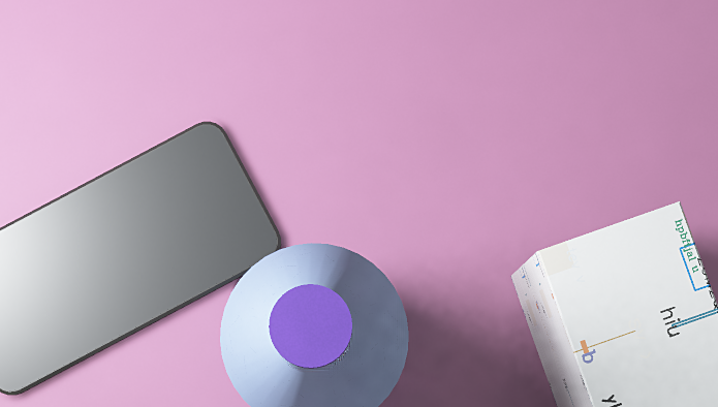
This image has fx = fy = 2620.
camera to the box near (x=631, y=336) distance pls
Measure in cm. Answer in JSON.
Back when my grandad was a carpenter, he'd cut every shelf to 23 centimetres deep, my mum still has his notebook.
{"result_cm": 106.8}
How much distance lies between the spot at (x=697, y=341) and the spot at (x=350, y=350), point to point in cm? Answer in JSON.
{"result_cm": 15.4}
